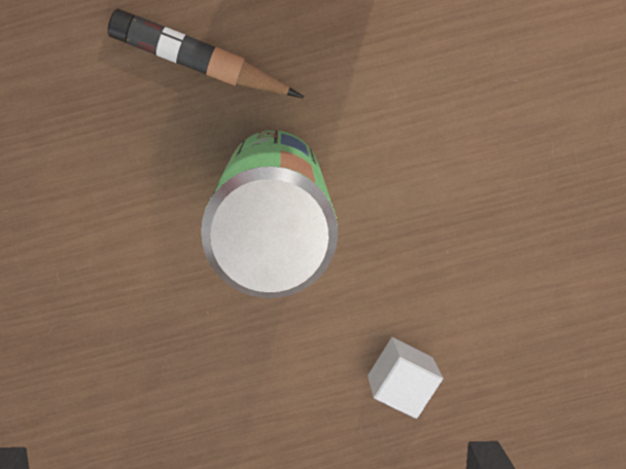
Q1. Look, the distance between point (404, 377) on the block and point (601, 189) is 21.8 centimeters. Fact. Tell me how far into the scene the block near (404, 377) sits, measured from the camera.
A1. 50.9 centimeters

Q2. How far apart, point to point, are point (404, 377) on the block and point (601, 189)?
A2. 21.8 centimeters

